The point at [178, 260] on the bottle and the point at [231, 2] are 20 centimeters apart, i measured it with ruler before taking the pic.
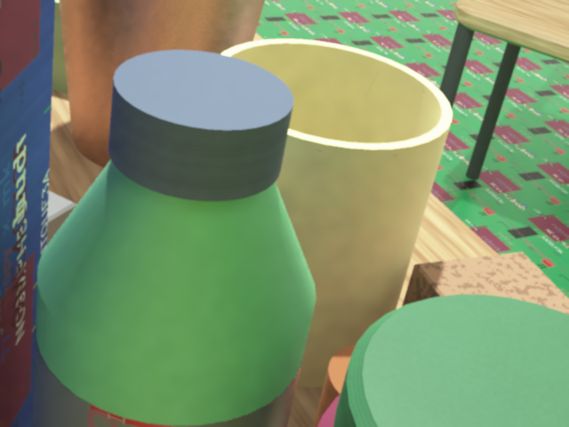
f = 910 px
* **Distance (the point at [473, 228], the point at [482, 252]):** 137.7 centimeters
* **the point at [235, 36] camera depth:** 34.2 centimeters
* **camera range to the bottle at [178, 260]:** 14.7 centimeters
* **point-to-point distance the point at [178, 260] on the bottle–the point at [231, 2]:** 20 centimeters
